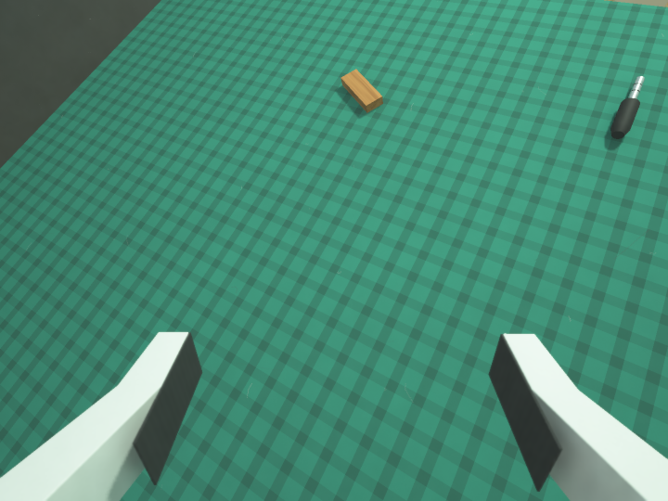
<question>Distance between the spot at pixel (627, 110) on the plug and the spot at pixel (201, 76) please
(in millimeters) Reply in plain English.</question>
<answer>It comes to 420mm.</answer>
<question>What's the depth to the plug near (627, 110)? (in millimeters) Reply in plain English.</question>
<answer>It's 287mm away.</answer>
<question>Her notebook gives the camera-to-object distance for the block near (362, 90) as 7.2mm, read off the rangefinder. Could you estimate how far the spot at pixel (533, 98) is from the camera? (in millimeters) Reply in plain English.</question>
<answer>About 325mm from the camera.</answer>
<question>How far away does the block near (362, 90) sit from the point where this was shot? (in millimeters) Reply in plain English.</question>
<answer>I think there's been a mix-up: it looks like 356mm, not 7.2mm.</answer>
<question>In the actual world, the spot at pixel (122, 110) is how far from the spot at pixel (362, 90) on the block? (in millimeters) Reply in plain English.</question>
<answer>Estimated: 286mm.</answer>
